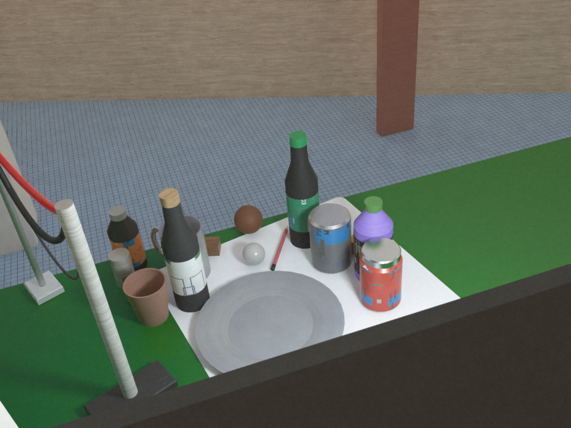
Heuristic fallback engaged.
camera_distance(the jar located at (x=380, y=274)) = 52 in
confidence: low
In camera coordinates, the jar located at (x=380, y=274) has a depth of 40.6 in.
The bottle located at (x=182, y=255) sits 41.2 in from the camera.
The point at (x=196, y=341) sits 41.3 in from the camera.
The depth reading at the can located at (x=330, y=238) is 43.9 in.
